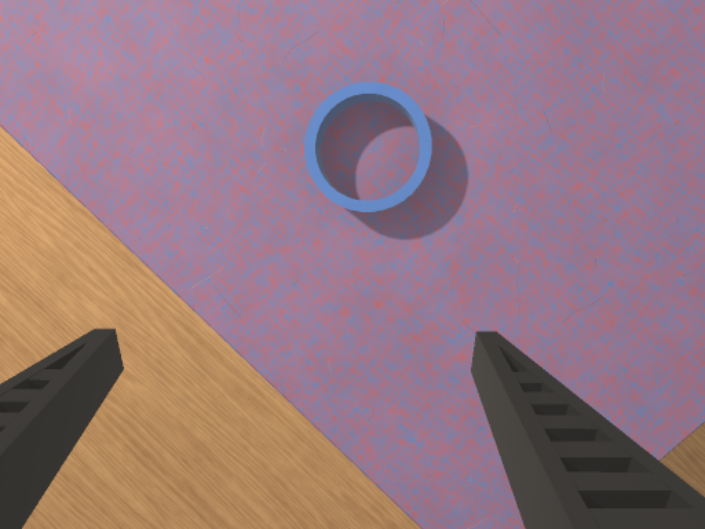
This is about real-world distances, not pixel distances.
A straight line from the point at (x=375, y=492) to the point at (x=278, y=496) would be 242mm long.
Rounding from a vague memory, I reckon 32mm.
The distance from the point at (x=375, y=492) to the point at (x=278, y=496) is 242mm.
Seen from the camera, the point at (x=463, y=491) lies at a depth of 391mm.
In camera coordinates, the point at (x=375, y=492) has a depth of 1185mm.
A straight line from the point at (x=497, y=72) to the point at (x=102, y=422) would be 1287mm long.
